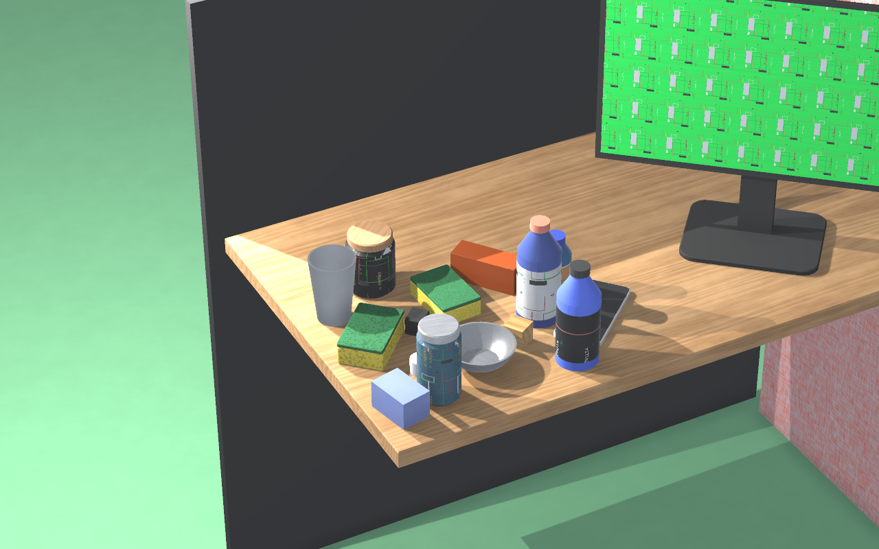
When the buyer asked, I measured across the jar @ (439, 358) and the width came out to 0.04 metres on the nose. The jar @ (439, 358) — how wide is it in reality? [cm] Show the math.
Real span ≈ 4.0 cm (your figure)
No estimate is needed, so the answer is 4.0 cm.
